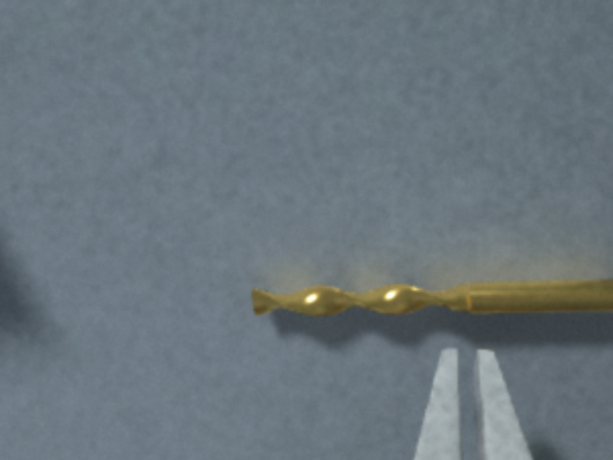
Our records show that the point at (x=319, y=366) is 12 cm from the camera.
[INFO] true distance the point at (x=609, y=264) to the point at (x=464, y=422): 4.2 cm
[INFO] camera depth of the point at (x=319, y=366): 12 cm
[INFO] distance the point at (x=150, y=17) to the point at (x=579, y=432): 10.3 cm
